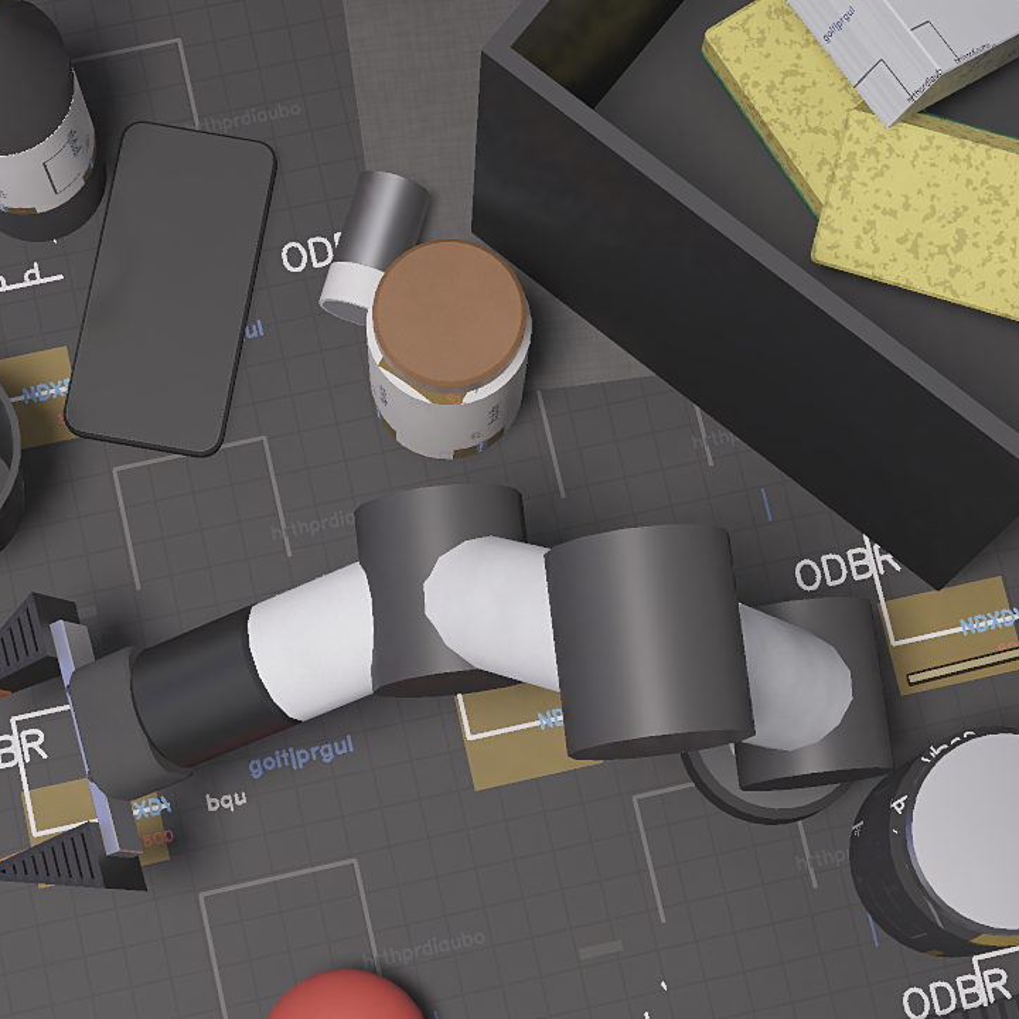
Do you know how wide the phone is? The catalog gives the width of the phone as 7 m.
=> I think there's been a mix-up: it looks like 7 cm, not 7 m.
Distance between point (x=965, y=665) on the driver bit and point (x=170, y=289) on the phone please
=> 38.3 cm
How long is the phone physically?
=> 14.5 cm
